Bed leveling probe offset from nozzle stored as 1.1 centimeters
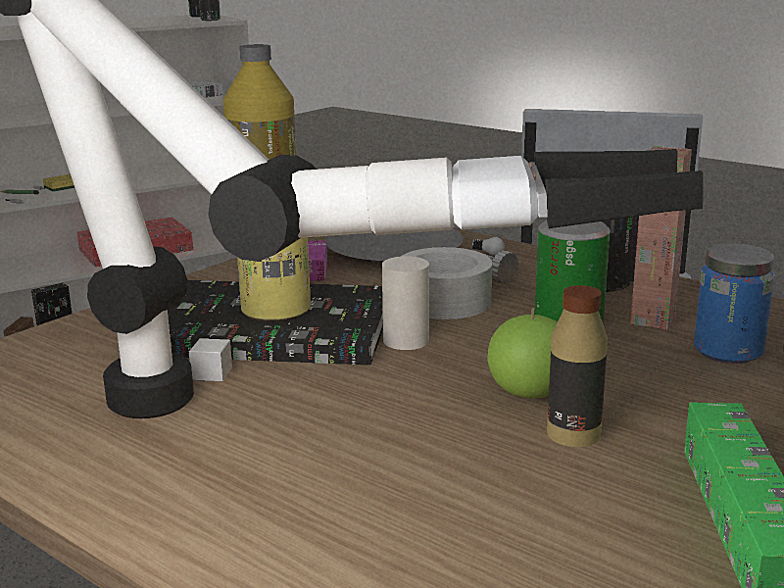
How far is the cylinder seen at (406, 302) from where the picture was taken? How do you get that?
Real size ≈ 9.5 cm
Edges: (405, 256), (405, 349)
Apparent size = 349 − 256 = 93 px
Focal length ≈ 970 px
Distance from the camera = focal length × real size ÷ apparent size = 970 × 9.5 ÷ 93 = 99.1 cm
